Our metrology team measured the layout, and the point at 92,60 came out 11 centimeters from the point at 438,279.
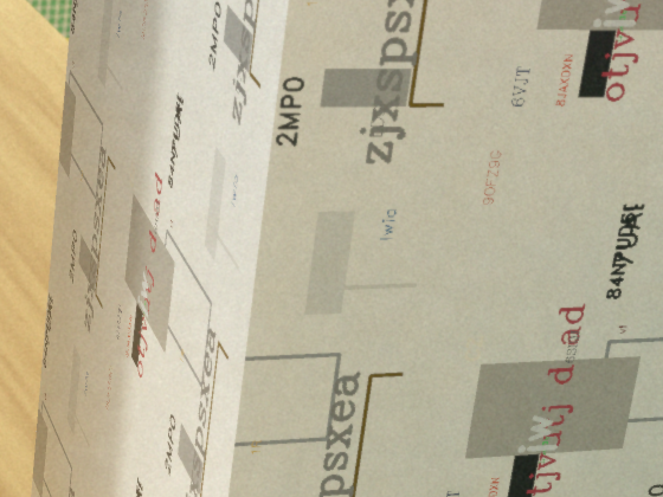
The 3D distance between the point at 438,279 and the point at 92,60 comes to 11 centimeters.
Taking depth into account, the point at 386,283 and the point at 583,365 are 4 centimeters apart.
